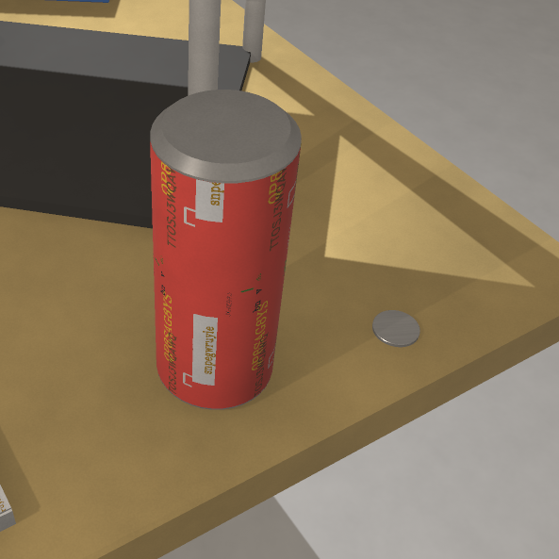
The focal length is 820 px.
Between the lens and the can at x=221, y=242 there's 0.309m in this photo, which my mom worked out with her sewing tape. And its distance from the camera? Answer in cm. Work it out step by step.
Depth = 30.9 cm (given)
Answer: 30.9 cm
